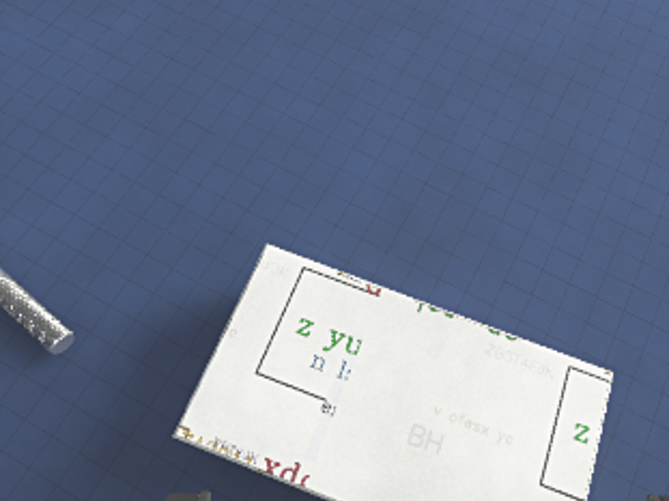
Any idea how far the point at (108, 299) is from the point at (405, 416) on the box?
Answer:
Roughly 105mm.
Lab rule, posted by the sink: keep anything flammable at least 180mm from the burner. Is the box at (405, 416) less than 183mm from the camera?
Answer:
Yes.
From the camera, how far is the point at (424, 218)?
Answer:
Roughly 192mm.
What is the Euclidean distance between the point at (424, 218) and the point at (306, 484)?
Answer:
Roughly 97mm.
